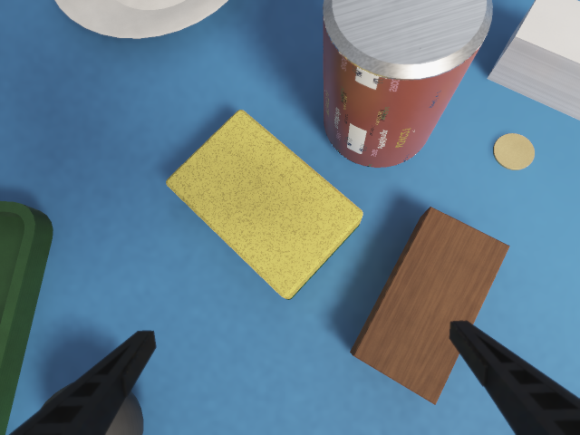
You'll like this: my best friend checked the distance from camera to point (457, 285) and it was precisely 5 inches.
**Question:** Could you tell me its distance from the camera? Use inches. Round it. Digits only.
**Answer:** 5

